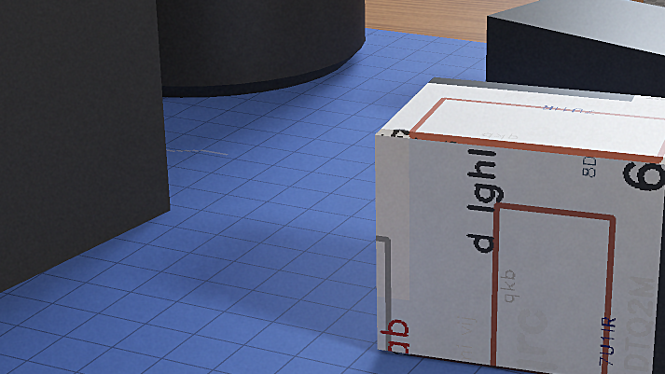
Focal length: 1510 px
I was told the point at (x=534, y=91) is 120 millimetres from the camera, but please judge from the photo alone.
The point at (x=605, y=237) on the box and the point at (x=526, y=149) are 17 millimetres apart.
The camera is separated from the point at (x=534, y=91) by 237 millimetres.
